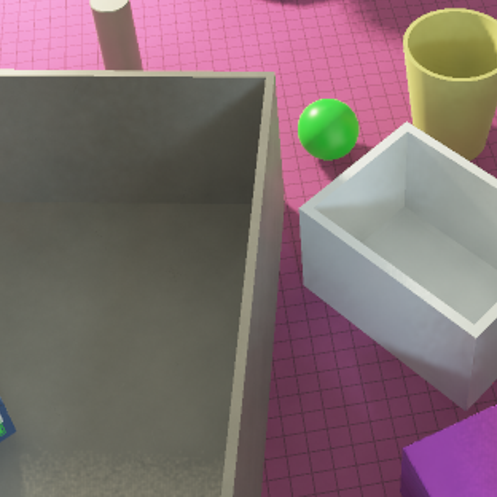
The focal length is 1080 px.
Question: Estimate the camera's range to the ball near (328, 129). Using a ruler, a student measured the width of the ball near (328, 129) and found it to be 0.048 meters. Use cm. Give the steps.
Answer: Physical size = 4.8 cm (given)
Opposite edges: (298, 129), (357, 129)
Size in pixels = 357 - 298 = 59 px
Distance = focal length * physical size / size in pixels = 1080 * 4.8 / 59 = 87.9 cm
